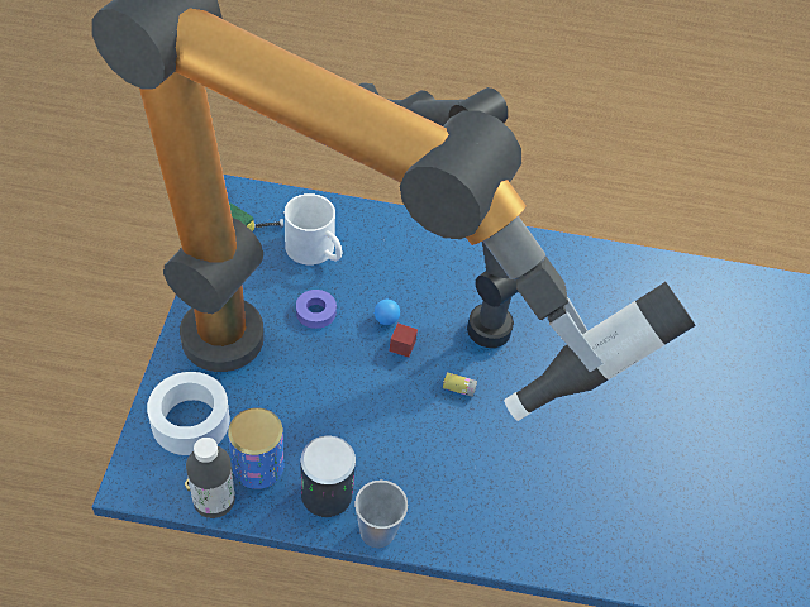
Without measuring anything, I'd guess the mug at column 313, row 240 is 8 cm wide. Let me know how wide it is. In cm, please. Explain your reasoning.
Depth ≈ 158.0 cm
Edge pixels: (285, 233), (334, 225)
Size in the image = sqrt((334 - 285)^2 + (233 - 225)^2) = 50 px
Focal length ≈ 950 px
True size = depth * size in the image / focal length = 158.0 * 50 / 950 = 8.3 cm
